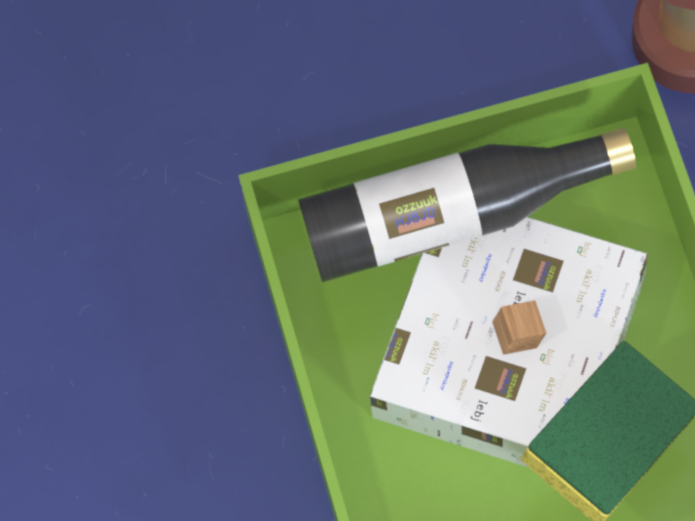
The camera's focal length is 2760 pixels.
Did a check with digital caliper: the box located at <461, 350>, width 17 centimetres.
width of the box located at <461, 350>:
17 centimetres
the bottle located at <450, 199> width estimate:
7 centimetres
